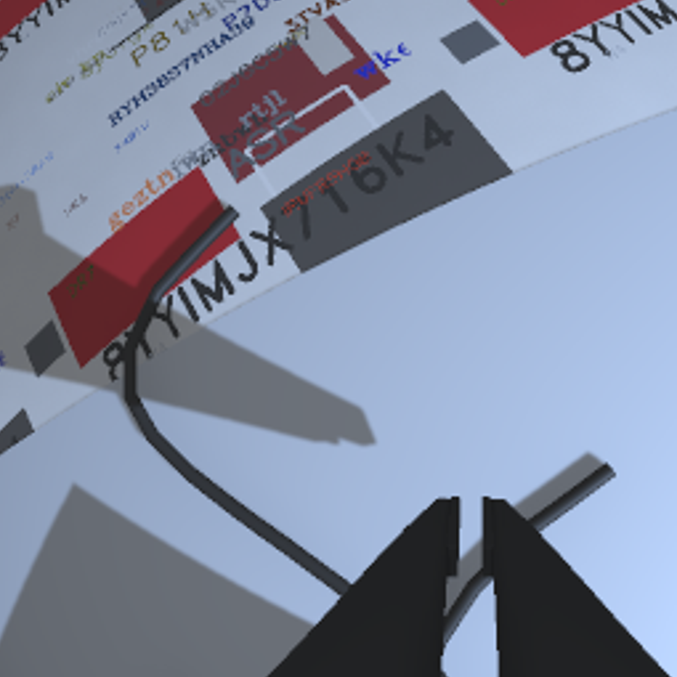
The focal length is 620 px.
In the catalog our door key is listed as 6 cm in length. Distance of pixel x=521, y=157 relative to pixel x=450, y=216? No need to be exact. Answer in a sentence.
Going straight from pixel x=450, y=216 to pixel x=521, y=157 covers 3 cm.
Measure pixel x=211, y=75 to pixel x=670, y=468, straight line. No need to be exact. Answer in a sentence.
Going straight from pixel x=211, y=75 to pixel x=670, y=468 covers 22 cm.
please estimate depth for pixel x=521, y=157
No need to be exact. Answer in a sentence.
The z-distance from the camera to pixel x=521, y=157 is 19 cm.
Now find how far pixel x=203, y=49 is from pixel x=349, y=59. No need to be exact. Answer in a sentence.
A string stretched from pixel x=349, y=59 to pixel x=203, y=49 would measure 6 cm.
